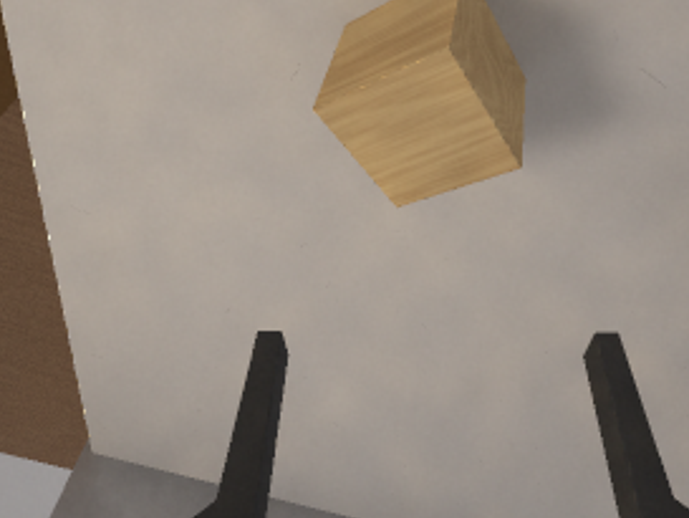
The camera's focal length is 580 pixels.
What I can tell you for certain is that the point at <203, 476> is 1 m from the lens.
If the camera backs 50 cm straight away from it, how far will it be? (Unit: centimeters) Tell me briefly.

That comes to 150 cm.

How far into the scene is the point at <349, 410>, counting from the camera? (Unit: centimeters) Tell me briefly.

It's 64.6 cm away.

